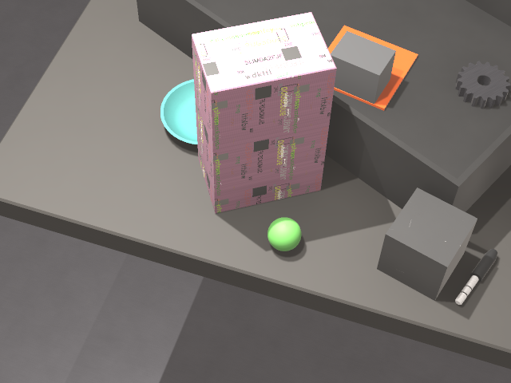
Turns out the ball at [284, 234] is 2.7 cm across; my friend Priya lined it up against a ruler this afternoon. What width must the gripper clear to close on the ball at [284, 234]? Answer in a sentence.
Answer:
The ball at [284, 234] measures 2.7 cm across.
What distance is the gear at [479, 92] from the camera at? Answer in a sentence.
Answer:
The camera is separated from the gear at [479, 92] by 85.3 cm.
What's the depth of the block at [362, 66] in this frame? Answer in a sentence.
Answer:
Relative to the camera, the block at [362, 66] sits at a depth of 82.8 cm.
